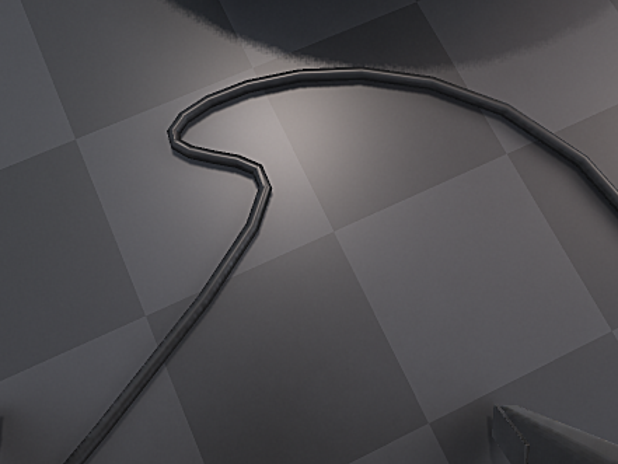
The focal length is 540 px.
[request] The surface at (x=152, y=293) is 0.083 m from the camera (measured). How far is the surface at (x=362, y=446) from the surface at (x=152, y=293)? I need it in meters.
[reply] 0.039 meters
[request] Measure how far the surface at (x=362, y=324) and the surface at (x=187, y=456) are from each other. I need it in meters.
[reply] 0.032 meters
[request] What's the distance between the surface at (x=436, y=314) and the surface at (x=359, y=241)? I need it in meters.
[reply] 0.016 meters
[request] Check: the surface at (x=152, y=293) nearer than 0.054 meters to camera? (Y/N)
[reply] N
